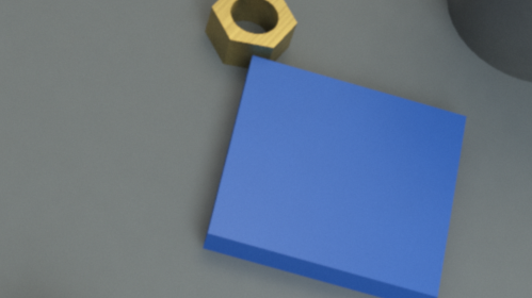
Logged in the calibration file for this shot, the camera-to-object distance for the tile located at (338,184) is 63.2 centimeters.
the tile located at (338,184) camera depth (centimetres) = 63.2
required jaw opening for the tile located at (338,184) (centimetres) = 7.6
